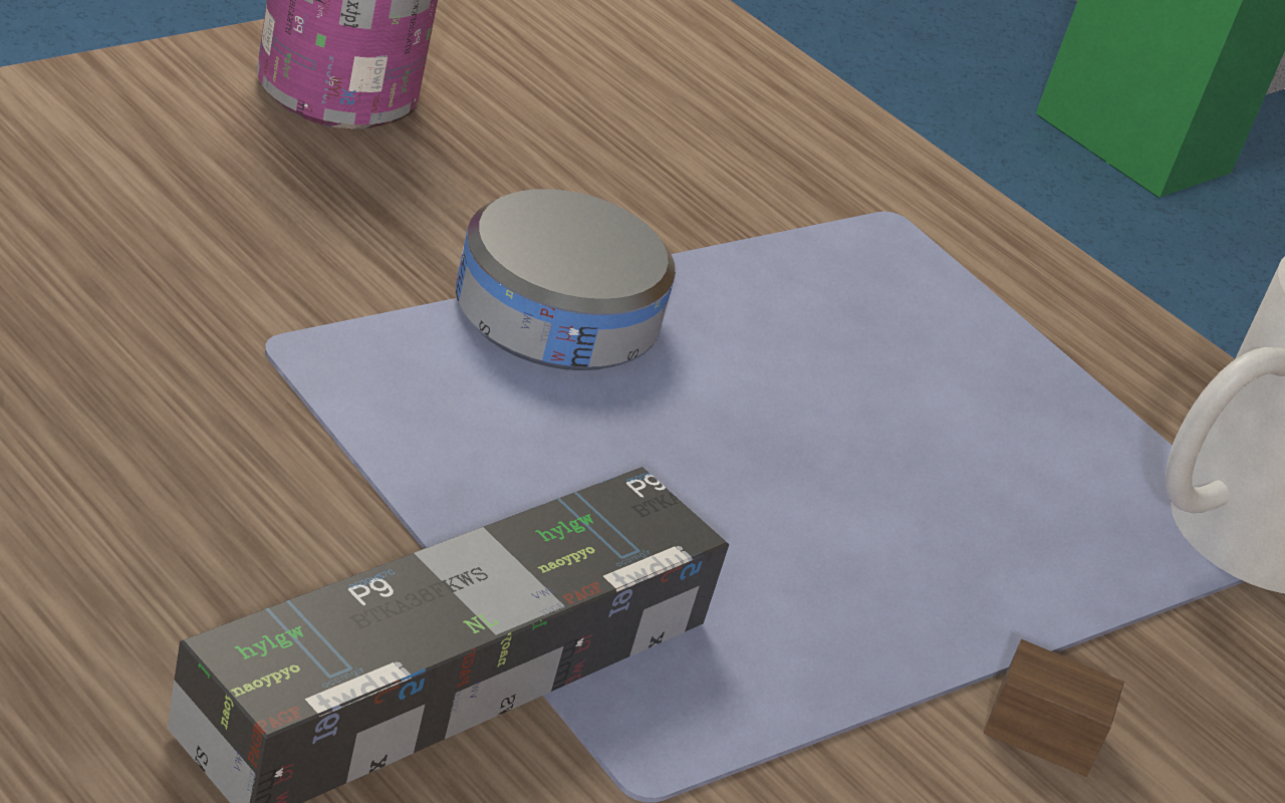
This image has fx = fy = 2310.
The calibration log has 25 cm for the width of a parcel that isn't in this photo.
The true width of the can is 8.2 cm.
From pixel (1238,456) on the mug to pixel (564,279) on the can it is 26.7 cm.
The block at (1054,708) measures 3.9 cm across.
